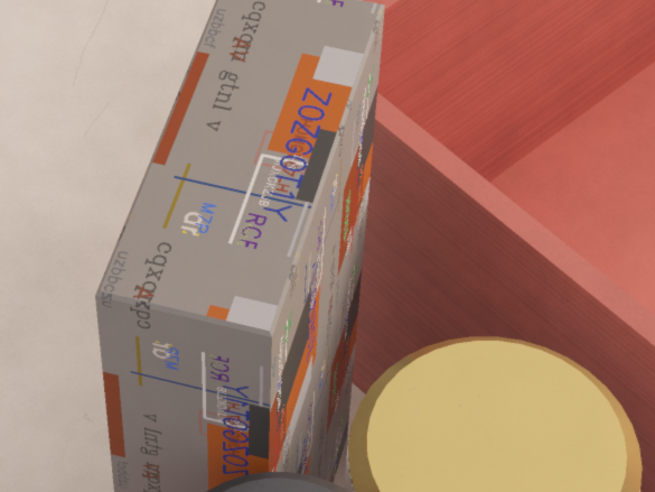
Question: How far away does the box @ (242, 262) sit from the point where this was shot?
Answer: 398 mm

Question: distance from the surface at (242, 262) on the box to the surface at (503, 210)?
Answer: 108 mm

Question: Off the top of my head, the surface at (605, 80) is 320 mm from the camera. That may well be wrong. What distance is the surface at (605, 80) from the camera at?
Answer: 661 mm

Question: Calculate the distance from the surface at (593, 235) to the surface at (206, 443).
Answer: 240 mm

